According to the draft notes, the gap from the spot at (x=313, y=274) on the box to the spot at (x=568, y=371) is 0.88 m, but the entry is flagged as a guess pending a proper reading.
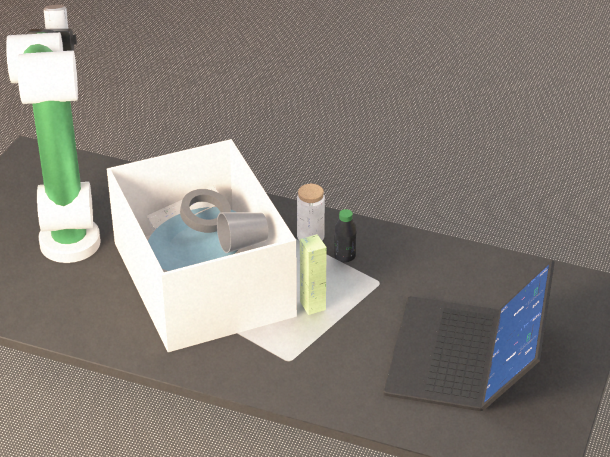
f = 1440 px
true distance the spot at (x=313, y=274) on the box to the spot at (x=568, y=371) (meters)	0.59
